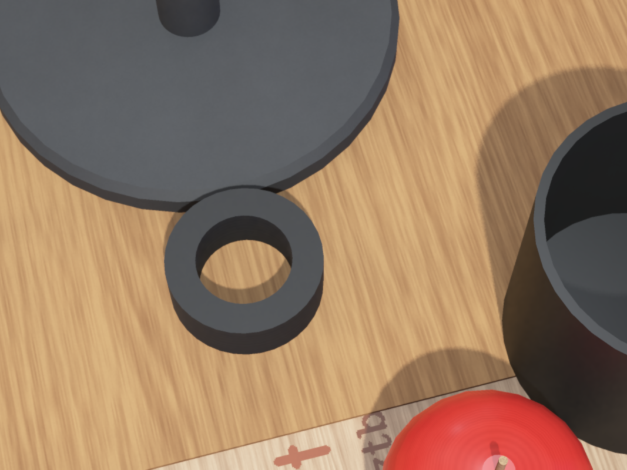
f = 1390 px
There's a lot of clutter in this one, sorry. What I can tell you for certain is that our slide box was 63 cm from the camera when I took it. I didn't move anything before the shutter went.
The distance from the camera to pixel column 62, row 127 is 48.4 cm.
